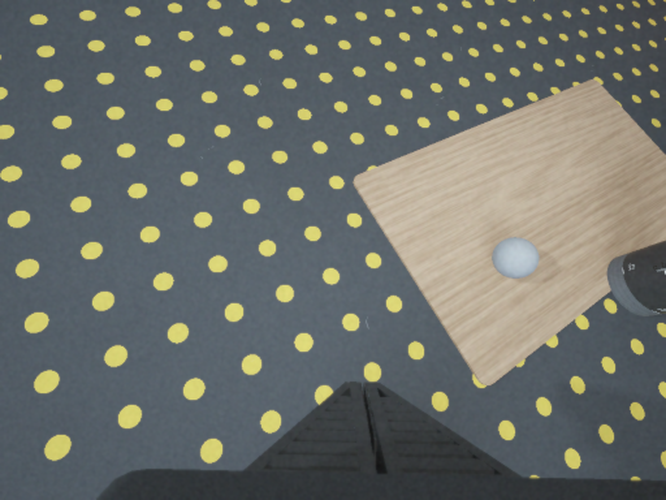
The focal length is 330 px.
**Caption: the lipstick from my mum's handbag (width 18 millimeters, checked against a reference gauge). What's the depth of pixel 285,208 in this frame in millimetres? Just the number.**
276

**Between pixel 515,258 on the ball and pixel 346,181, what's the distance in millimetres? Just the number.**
153

